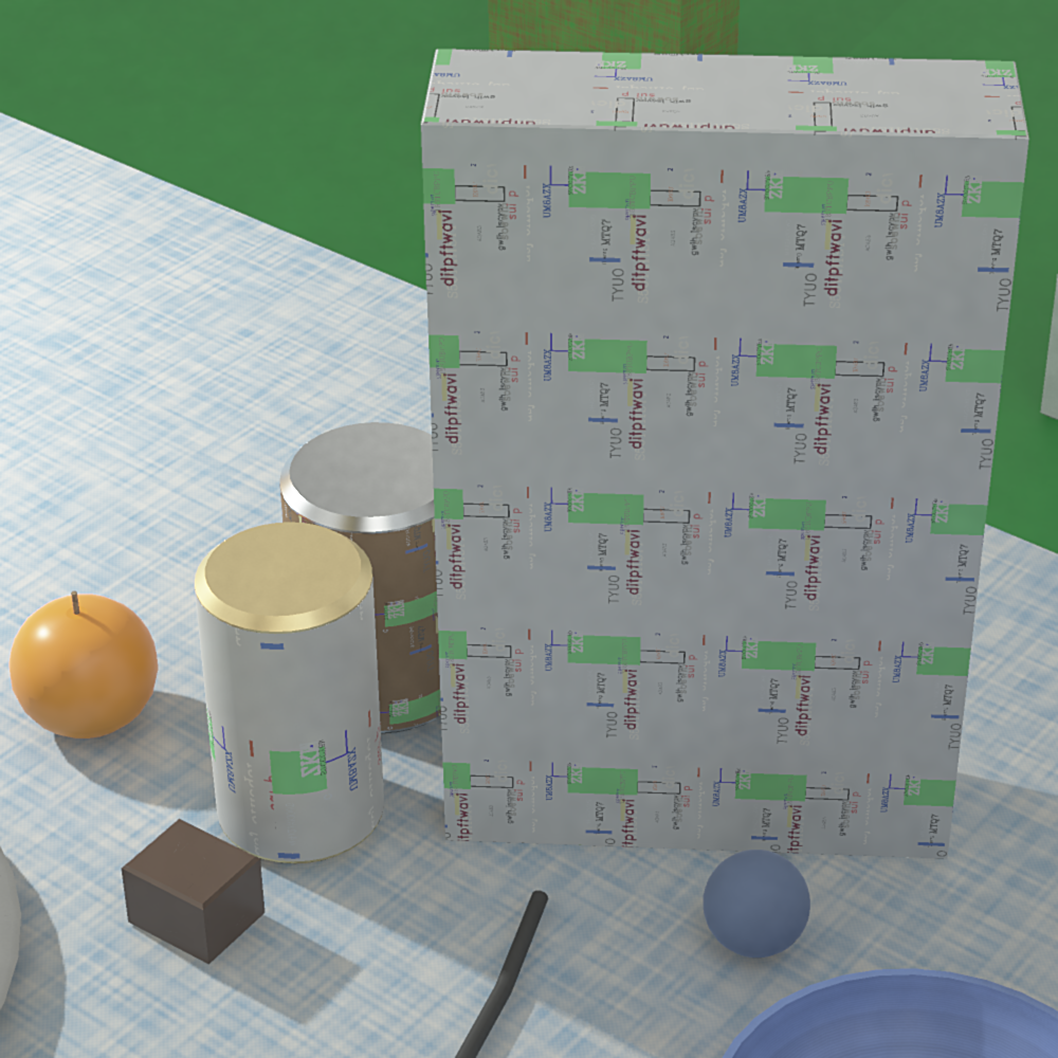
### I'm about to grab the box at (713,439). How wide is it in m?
0.195 meters

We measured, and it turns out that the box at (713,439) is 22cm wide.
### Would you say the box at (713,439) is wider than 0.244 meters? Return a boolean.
False

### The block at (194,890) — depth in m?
1.133 meters

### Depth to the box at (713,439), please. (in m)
1.072 meters

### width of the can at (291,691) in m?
0.073 meters

